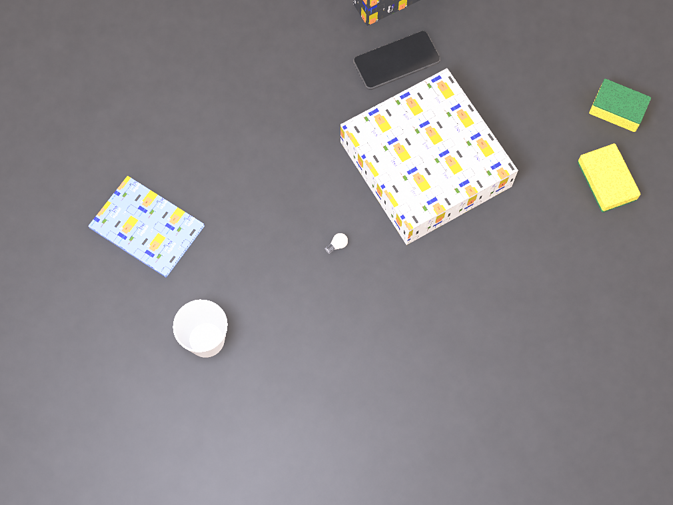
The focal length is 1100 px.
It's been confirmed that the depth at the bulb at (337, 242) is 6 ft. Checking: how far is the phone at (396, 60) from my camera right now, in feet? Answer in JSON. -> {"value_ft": 6}
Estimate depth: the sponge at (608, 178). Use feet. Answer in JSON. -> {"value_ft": 6}
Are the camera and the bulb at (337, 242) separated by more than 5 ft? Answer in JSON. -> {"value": true}
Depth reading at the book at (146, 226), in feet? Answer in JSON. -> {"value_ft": 6}
